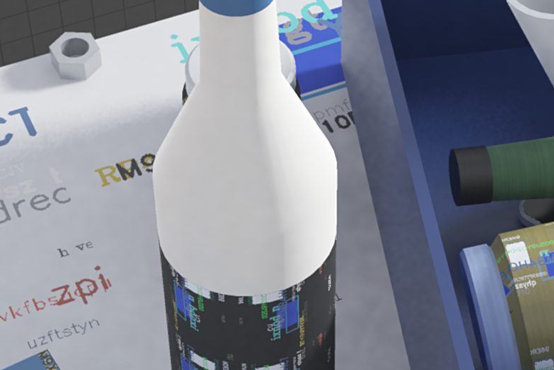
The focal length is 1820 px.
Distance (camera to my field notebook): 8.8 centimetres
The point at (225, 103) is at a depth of 70 centimetres.
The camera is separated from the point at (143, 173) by 101 centimetres.
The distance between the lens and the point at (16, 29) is 130 centimetres.
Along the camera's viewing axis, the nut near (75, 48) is 107 centimetres out.
